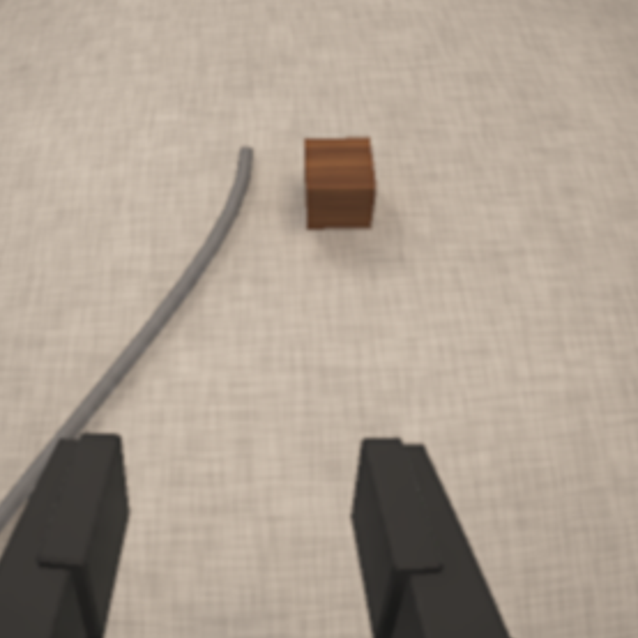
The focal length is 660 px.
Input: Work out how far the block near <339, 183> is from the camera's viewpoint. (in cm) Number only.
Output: 20.9
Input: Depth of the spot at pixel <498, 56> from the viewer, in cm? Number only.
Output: 27.6
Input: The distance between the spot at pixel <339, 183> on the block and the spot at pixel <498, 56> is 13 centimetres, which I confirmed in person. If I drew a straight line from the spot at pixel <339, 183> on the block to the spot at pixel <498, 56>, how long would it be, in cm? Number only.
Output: 13
